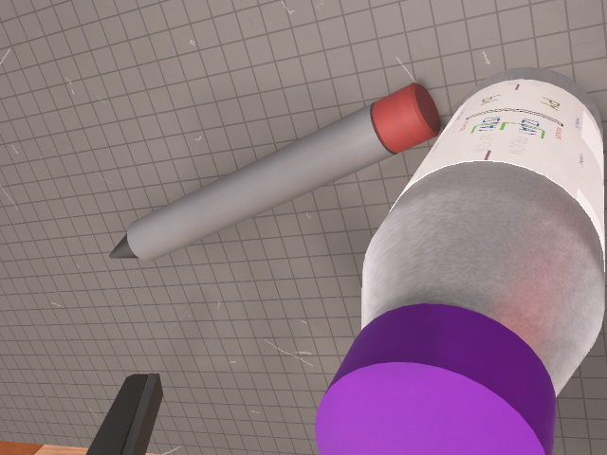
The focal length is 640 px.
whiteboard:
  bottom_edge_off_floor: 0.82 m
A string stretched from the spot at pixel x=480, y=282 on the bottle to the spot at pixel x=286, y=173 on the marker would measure 0.119 m.
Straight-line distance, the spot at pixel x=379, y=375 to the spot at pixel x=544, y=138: 0.072 m.
